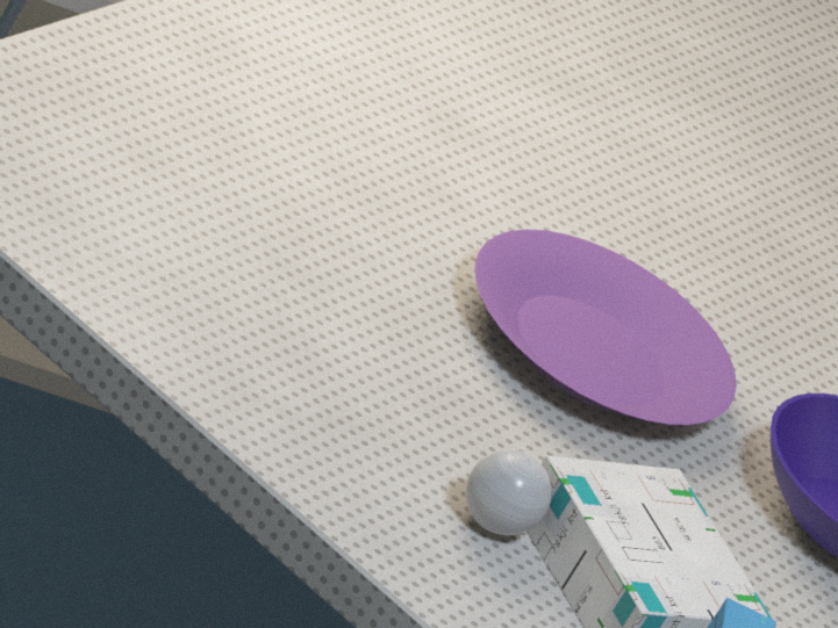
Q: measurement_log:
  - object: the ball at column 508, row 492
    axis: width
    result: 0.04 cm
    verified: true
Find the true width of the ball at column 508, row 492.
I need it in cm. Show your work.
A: 0.04 cm can't be right, so I'll go by the picture.
Distance ≈ 311.6 cm
Endpoints: (465, 492), (550, 492)
Size in the image = 550 − 465 = 85 px
Focal length ≈ 6290 px
Physical size = distance × size in the image ÷ focal length = 311.6 × 85 ÷ 6290 = 4.2 cm
